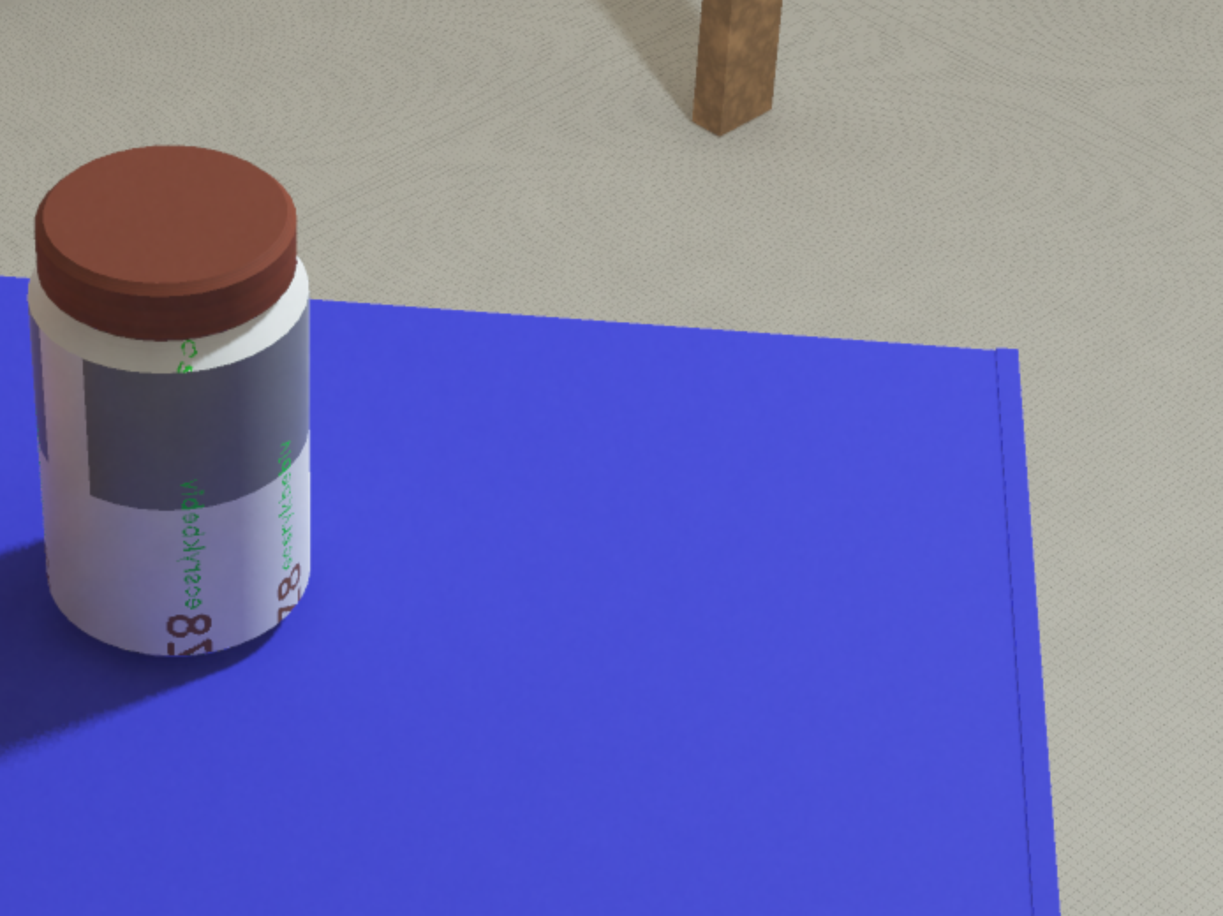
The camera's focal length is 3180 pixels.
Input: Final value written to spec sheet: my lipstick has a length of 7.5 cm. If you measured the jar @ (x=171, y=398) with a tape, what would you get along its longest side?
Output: Approximately 11.4 cm.
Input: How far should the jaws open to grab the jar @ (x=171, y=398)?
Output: Approximately 5.9 cm.
